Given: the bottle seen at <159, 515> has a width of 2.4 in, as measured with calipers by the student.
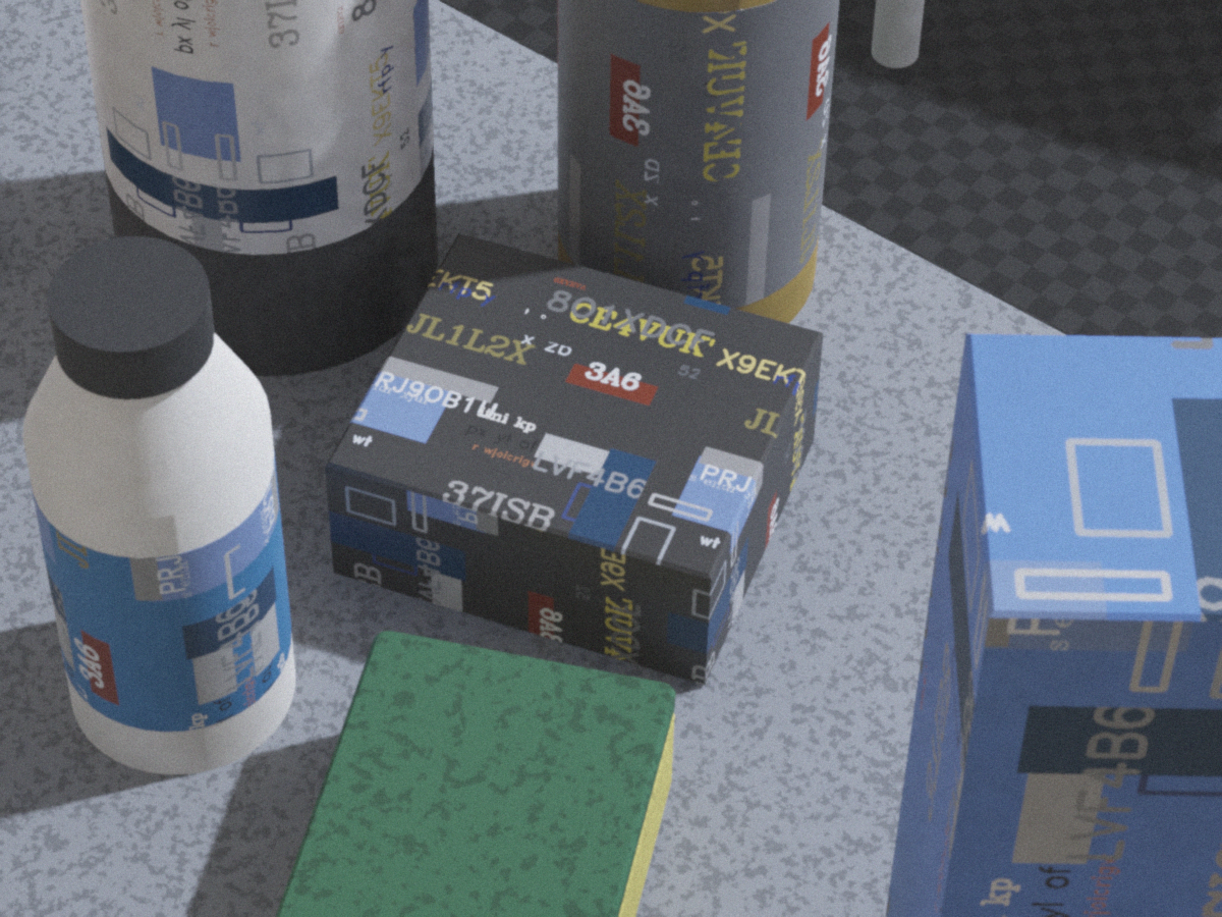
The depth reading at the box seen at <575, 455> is 35.4 in.
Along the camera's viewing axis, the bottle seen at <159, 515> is 31.6 in out.
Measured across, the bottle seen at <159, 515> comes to 2.4 in.
